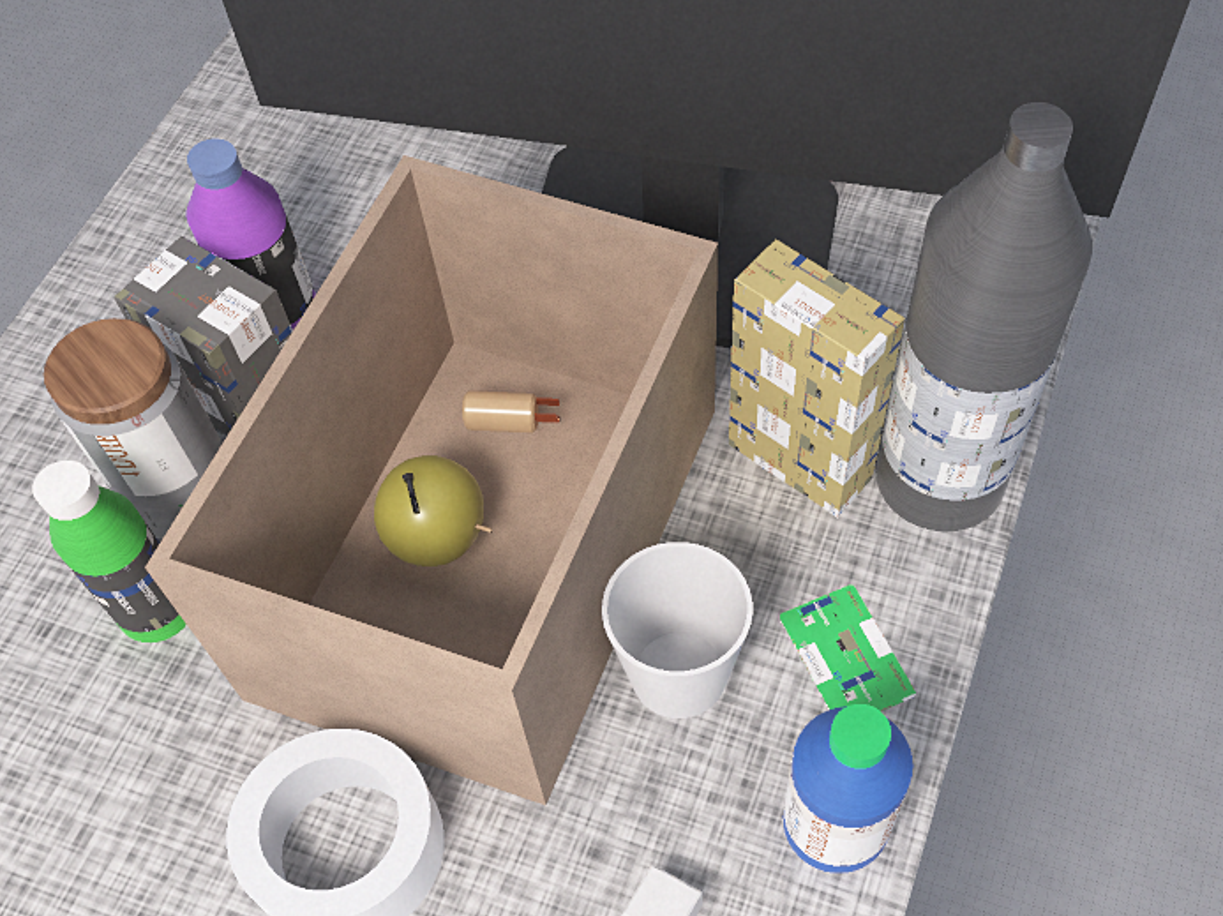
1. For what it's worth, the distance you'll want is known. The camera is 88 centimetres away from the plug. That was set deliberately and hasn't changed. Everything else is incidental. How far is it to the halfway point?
44 centimetres
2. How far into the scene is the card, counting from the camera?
Approximately 83.4 centimetres
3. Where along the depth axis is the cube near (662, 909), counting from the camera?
Approximately 72.8 centimetres
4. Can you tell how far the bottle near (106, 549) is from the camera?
Approximately 74 centimetres
